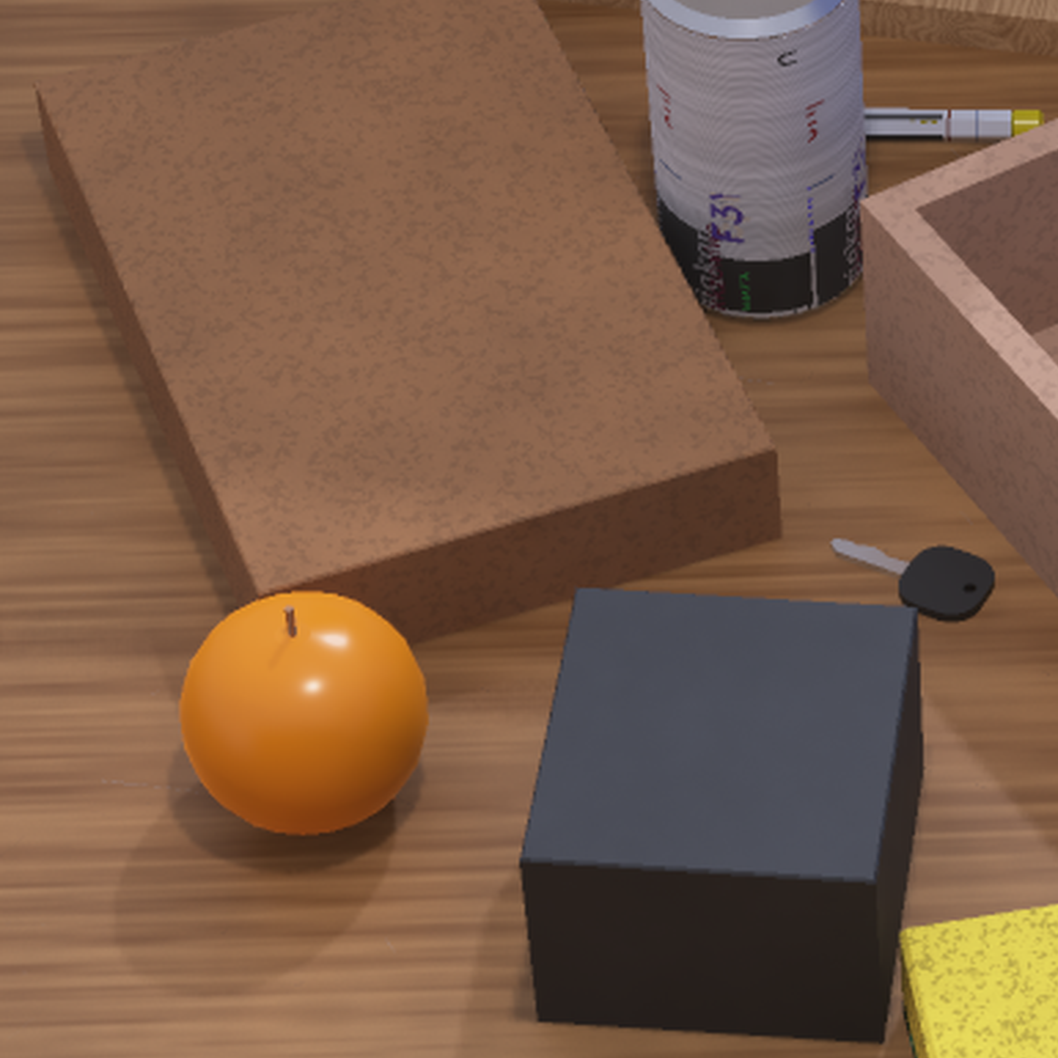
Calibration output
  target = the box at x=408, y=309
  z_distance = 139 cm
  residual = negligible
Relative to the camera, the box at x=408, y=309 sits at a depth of 139 cm.
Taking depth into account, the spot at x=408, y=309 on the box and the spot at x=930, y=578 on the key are 14 cm apart.
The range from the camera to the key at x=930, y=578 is 137 cm.
